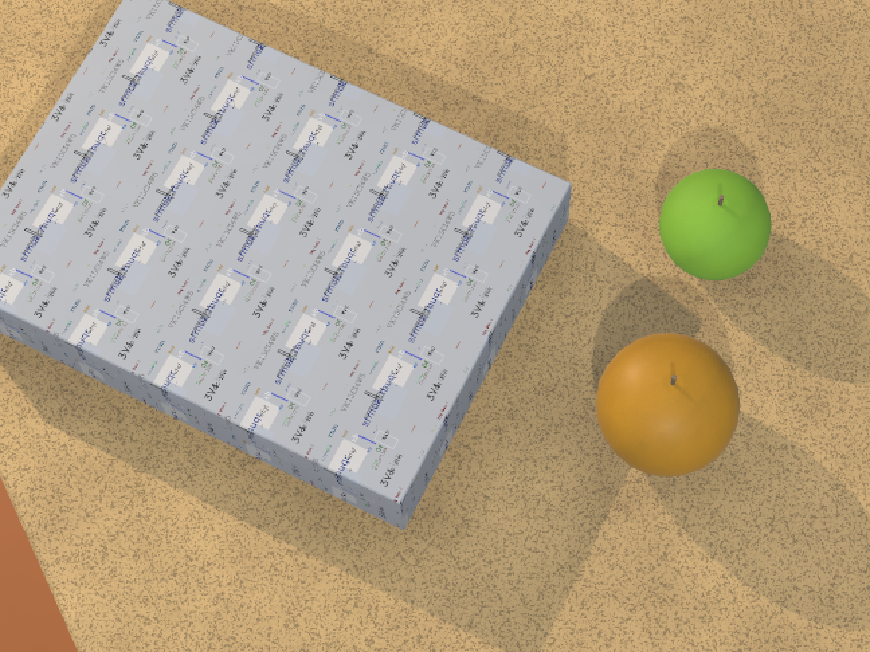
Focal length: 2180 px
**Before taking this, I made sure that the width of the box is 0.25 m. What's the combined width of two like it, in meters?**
0.5 m

